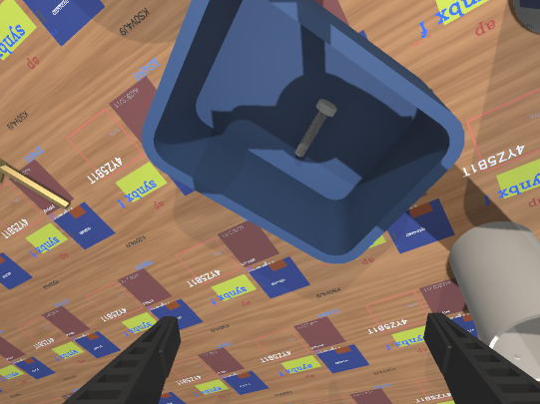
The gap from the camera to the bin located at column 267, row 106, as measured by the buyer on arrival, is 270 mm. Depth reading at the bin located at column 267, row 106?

270 mm

